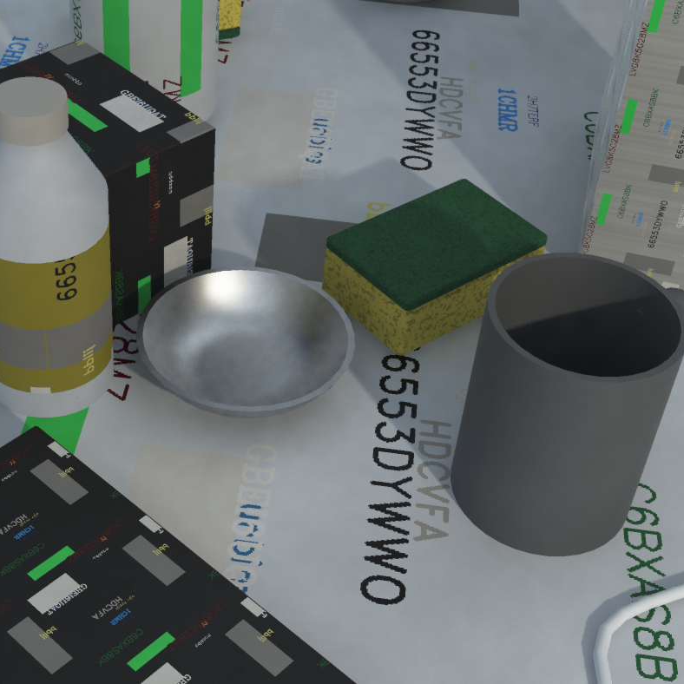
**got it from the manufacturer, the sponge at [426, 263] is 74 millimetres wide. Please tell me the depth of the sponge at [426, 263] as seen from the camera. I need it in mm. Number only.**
692

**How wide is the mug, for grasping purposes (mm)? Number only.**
81

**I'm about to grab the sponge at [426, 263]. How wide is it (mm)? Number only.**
74

